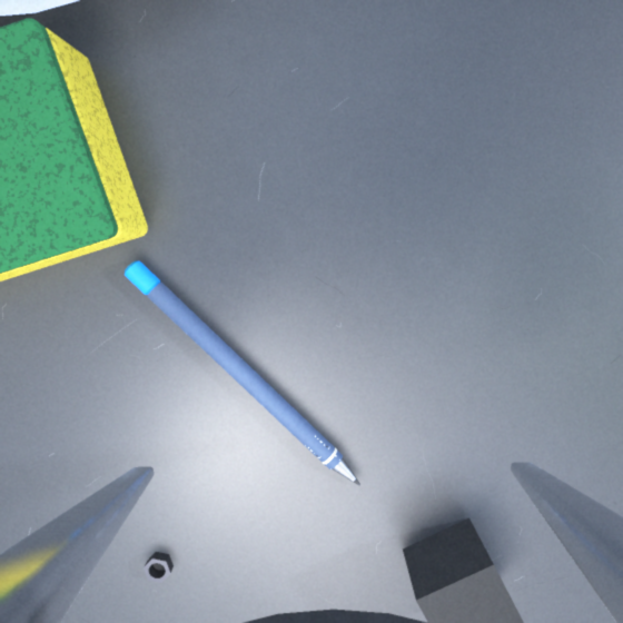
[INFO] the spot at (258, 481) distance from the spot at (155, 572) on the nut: 2.3 in.
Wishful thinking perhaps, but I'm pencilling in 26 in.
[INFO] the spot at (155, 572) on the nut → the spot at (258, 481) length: 2.3 in.
